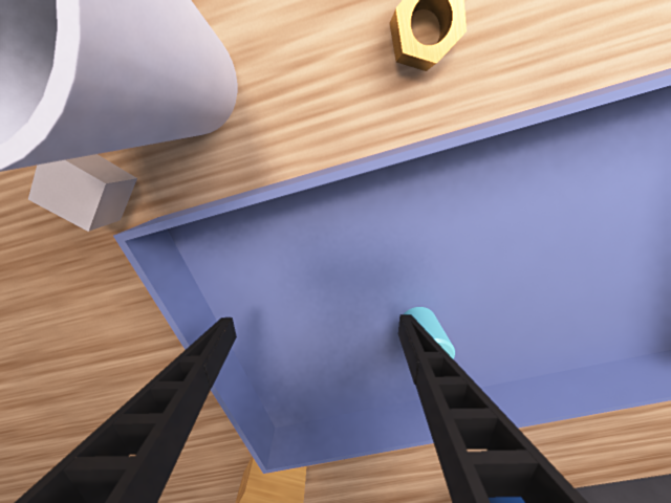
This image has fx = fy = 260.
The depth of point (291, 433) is 0.2 m.
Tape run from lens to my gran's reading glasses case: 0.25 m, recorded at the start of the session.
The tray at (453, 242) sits 0.15 m from the camera.
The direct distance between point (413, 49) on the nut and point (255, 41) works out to 0.07 m.
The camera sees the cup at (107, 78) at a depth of 0.05 m.
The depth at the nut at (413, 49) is 0.11 m.
